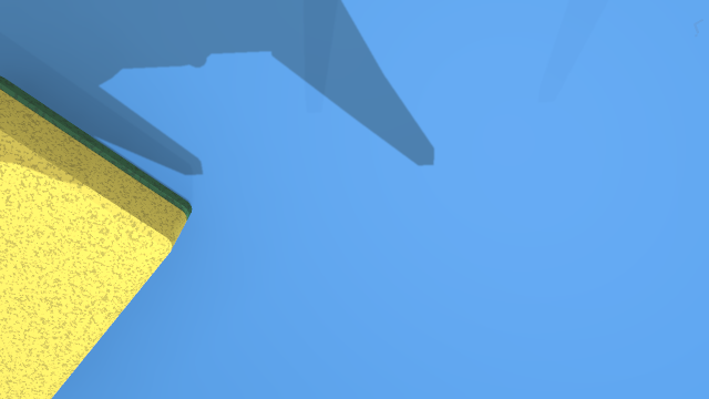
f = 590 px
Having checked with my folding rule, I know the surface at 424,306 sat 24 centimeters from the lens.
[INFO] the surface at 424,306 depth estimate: 24 centimeters
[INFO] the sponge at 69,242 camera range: 19.1 centimeters
